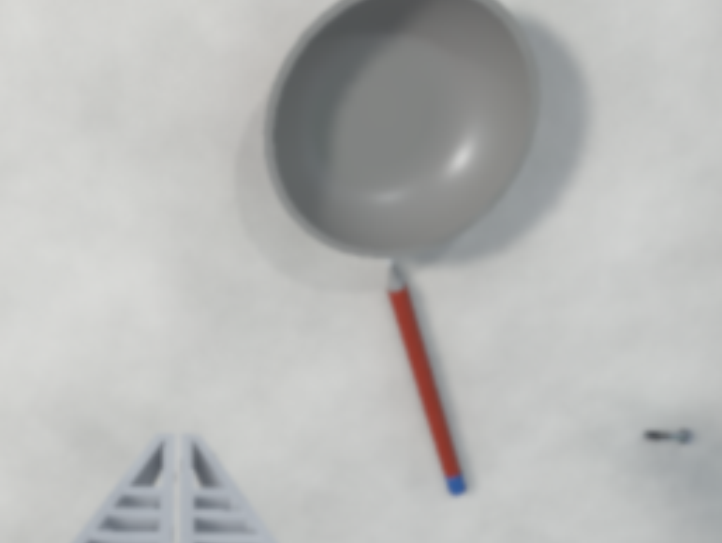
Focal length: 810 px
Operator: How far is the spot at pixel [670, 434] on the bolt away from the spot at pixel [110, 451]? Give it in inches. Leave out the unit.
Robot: 9.3
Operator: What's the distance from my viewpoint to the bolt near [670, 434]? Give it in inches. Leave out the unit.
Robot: 14.7
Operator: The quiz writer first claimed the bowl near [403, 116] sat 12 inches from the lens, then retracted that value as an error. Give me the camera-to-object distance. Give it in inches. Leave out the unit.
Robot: 11.6
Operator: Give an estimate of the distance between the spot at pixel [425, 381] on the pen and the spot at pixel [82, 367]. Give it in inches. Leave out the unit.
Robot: 5.4
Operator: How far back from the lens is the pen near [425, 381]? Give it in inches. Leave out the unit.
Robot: 13.1
